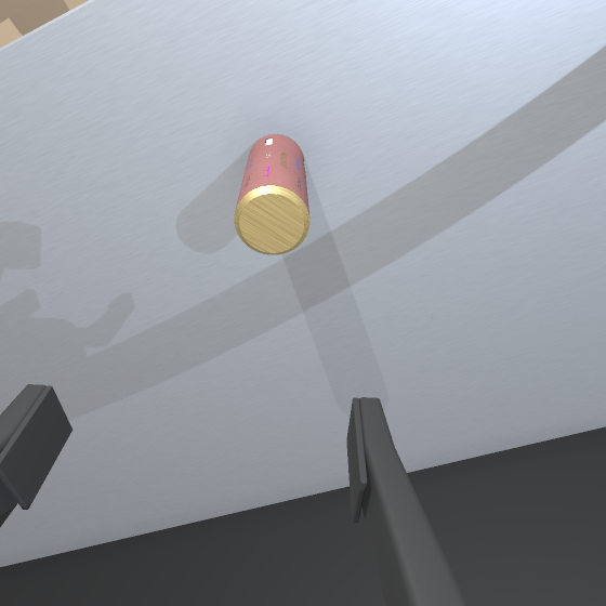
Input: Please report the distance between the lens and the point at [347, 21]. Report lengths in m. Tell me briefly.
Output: Close to 0.335 meters.
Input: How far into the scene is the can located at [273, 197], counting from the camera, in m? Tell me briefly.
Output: Estimated at 0.28 meters.
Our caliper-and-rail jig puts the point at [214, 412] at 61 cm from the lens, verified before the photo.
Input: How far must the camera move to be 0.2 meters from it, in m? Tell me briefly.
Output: That comes to 0.41 meters.
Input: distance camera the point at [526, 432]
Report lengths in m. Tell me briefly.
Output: That's 0.657 meters.
